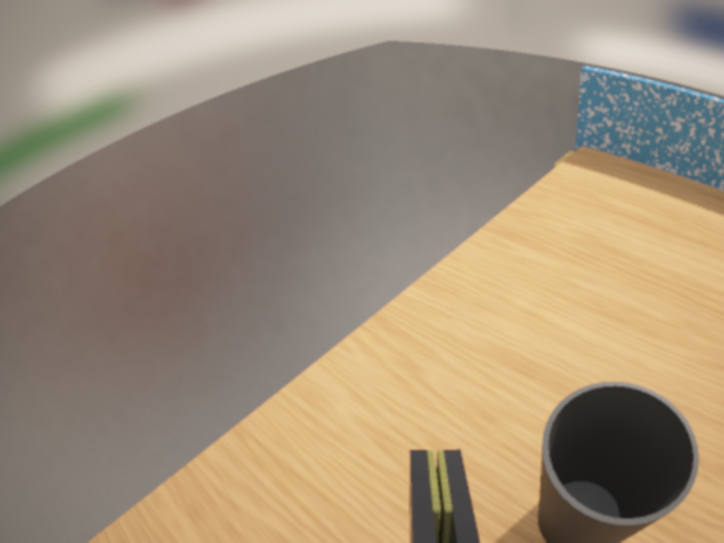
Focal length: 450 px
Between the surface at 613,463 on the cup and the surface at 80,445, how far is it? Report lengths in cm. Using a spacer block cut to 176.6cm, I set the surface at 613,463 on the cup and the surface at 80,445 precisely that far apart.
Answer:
176.6
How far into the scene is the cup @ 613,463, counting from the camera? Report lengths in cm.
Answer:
27.5
